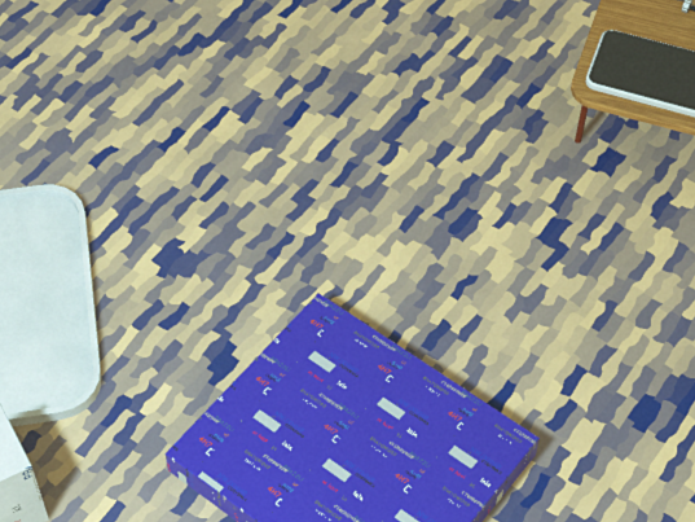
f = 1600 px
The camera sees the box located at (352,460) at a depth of 1.31m.
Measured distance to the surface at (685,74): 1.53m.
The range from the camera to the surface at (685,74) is 1.53m.
